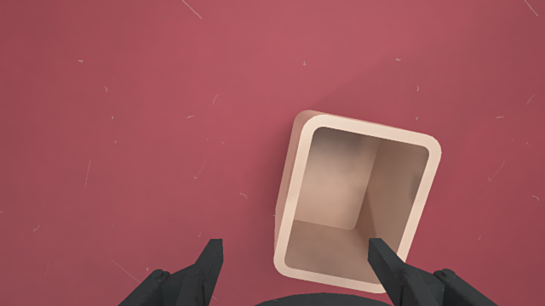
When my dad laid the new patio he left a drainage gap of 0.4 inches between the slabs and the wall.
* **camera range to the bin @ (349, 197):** 10 inches
